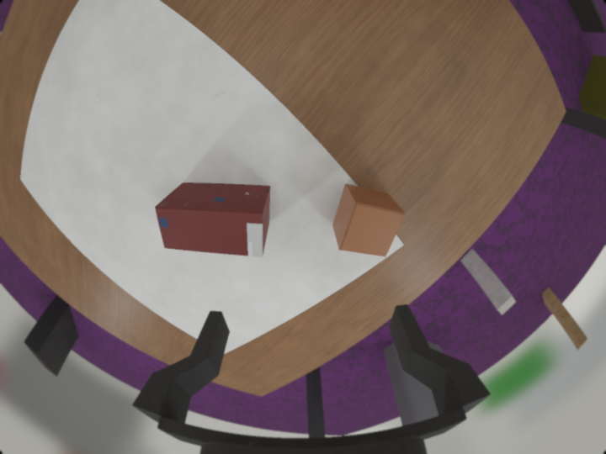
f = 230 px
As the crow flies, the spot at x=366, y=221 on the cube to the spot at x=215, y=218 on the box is 10.2 cm.
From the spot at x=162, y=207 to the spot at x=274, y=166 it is 9 cm.
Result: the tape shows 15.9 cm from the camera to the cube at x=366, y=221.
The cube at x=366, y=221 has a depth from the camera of 15.9 cm.
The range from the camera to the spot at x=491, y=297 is 89.3 cm.
